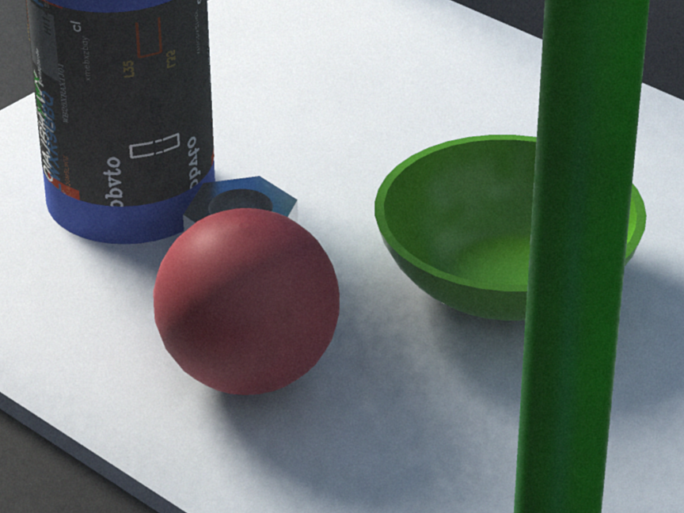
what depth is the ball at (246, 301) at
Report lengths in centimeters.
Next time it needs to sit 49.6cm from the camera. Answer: 60.6
